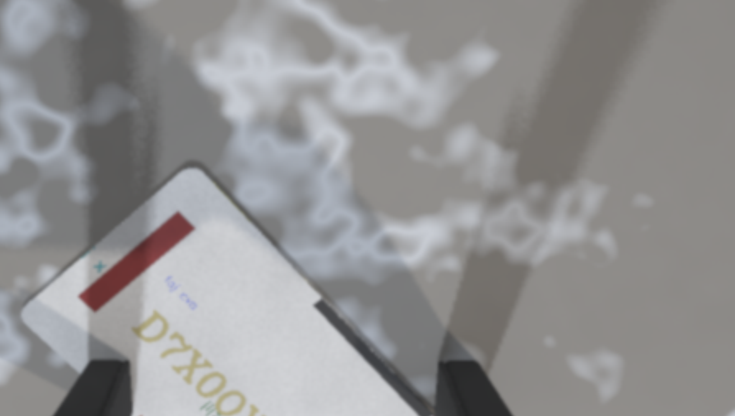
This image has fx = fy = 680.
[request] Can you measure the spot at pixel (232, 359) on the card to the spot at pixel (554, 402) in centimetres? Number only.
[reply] 7.5
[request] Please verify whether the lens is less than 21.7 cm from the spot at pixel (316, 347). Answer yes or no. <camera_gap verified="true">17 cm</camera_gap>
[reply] Yes.
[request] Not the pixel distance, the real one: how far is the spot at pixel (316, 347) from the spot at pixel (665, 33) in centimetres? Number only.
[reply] 10.6
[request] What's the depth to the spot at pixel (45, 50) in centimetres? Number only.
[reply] 13.9
